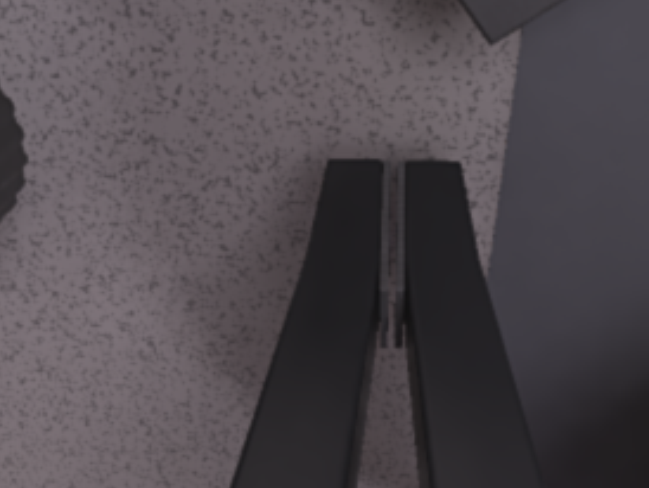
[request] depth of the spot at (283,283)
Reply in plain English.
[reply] Measured from the camera, the spot at (283,283) is 16.6 centimeters away.
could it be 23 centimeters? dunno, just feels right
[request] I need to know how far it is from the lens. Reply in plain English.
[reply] The camera is separated from the spot at (283,283) by 16.6 centimeters.
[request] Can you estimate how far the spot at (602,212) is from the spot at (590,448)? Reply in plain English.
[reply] Measured point to point, the spot at (590,448) and the spot at (602,212) are 6.4 centimeters apart.
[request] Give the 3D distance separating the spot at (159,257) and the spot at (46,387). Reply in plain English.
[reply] The straight-line distance between the spot at (159,257) and the spot at (46,387) is 5.6 centimeters.
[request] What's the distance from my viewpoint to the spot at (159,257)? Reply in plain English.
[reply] Measured from the camera, the spot at (159,257) is 16.9 centimeters away.
